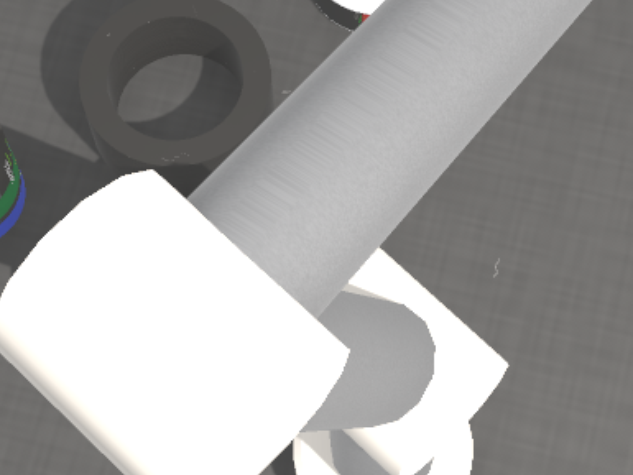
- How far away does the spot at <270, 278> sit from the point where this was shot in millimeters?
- 535 millimeters.
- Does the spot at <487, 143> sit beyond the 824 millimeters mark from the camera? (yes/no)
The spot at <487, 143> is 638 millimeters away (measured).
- No.
